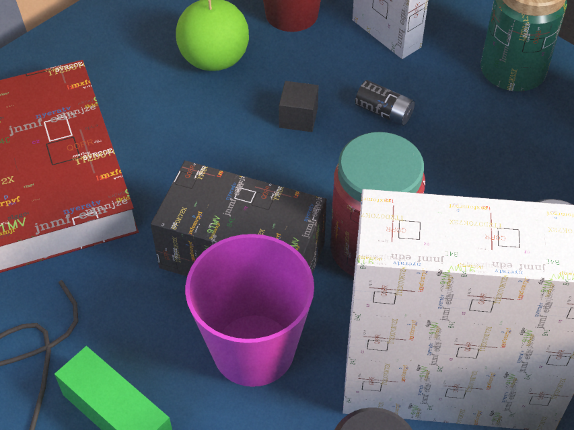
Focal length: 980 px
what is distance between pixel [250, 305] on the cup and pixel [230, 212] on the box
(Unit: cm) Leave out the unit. 7.6
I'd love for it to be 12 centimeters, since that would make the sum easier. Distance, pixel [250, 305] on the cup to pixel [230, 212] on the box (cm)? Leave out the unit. 7.6
